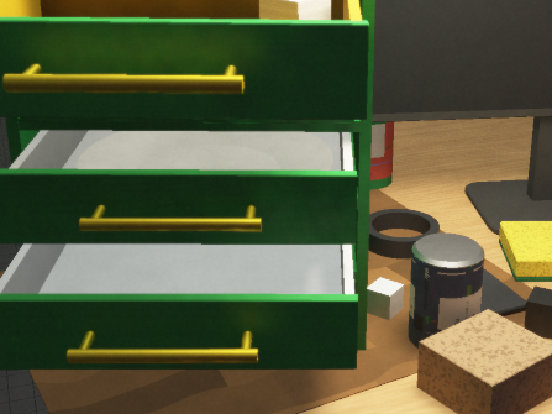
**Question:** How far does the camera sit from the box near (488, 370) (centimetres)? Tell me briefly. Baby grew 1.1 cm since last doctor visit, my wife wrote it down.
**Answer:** Looks like 84.8 cm.

